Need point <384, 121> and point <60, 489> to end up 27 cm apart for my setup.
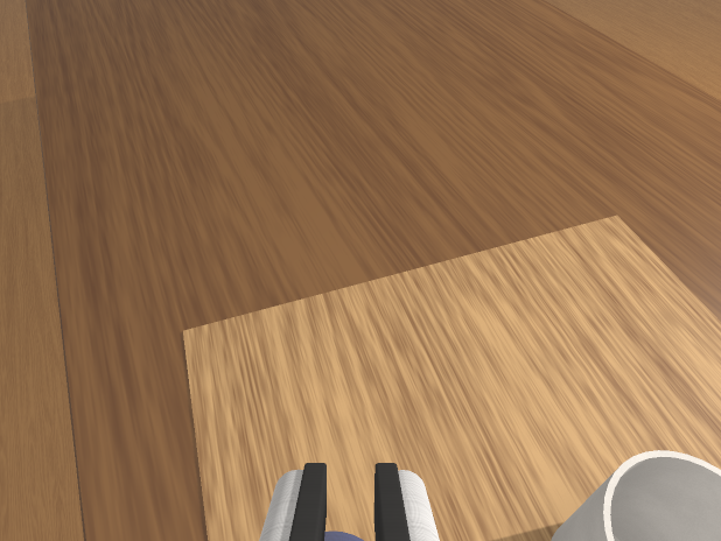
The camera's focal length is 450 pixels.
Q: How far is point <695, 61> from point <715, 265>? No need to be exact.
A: From point <695, 61> to point <715, 265> it is 215 cm.
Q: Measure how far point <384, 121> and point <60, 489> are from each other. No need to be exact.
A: In the real scene, point <384, 121> and point <60, 489> are separated by 92 cm, point to point.
